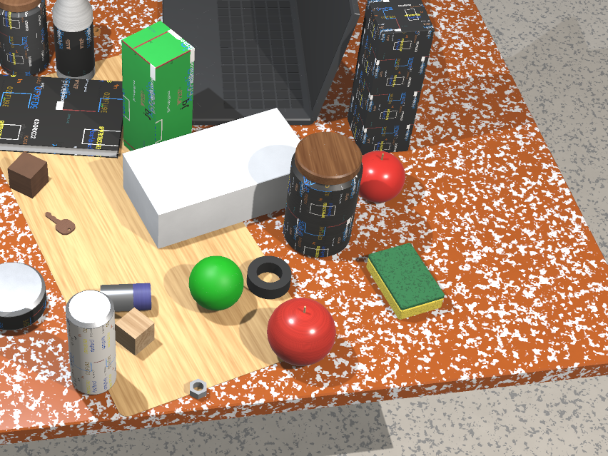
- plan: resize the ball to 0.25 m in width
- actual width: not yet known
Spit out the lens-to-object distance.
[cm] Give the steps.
Actual size ≈ 6.5 cm
Edge pixels: (189, 282), (243, 282)
Size in the image = 243 - 189 = 54 px
Focal length ≈ 1210 px
Depth = focal length · actual size / size in the image = 1210 · 6.5 / 54 = 145.6 cm
